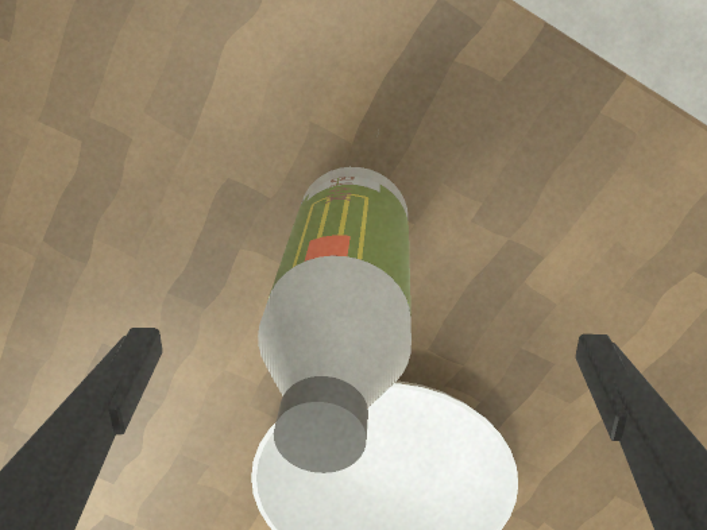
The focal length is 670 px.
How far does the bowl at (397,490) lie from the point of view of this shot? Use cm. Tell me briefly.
It's 45.8 cm away.
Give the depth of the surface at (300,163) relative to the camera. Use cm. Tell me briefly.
35.6 cm.
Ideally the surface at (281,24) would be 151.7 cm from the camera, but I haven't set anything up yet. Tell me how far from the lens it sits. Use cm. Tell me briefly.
32.4 cm or so.
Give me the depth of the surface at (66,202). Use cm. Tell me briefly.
The depth is 37.6 cm.
